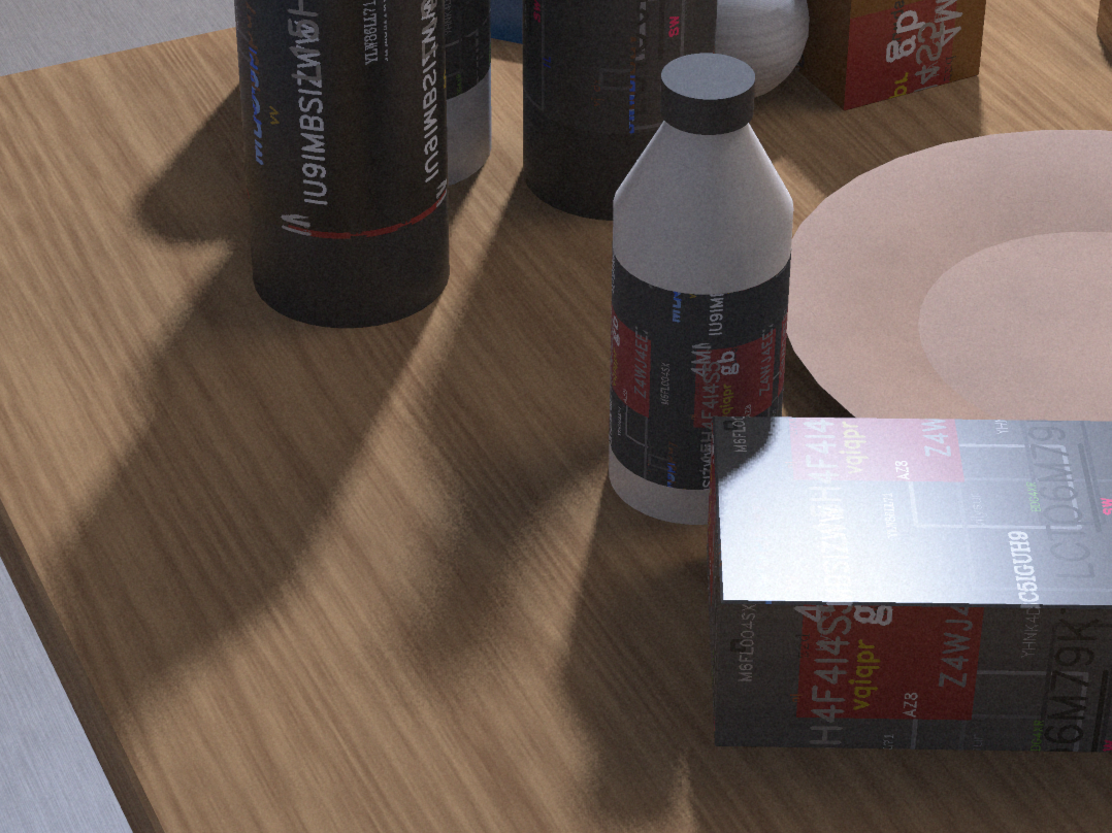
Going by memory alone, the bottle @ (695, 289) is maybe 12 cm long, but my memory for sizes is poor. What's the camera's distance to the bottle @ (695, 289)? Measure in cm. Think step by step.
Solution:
Actual span ≈ 16.5 cm
Edges: (695, 524), (707, 54)
Apparent span = √((707 − 695)² + (524 − 54)²) = 470 px
Focal length ≈ 2970 px
Depth = focal length × actual span ÷ apparent span = 2970 × 16.5 ÷ 470 = 104.3 cm
